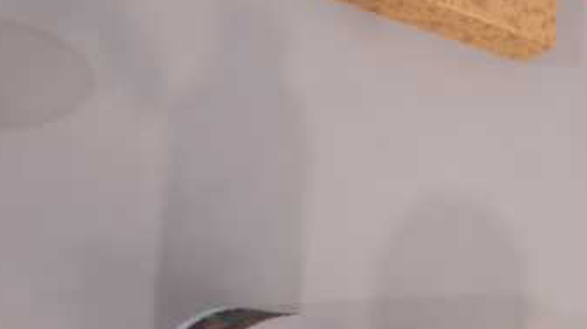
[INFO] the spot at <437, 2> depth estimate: 266 millimeters
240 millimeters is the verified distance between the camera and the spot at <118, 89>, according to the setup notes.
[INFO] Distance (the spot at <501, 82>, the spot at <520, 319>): 118 millimeters
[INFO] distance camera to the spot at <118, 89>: 240 millimeters
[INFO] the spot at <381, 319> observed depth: 262 millimeters
